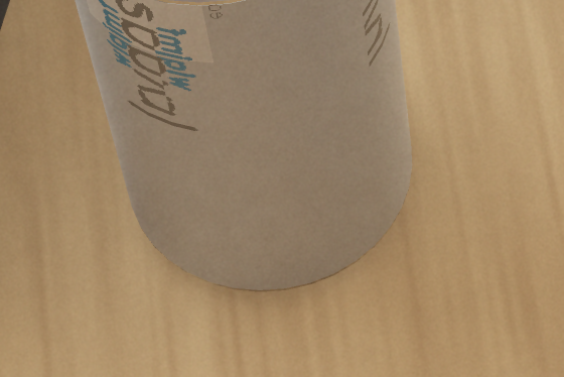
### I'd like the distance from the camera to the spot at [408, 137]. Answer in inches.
25.8 inches from the camera.

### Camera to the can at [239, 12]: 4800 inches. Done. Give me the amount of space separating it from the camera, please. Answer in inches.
I think there's been a mix-up: it looks like 22.1 inches, not 4800 inches.

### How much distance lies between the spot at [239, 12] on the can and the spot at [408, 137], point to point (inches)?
Roughly 4.1 inches in a straight line.

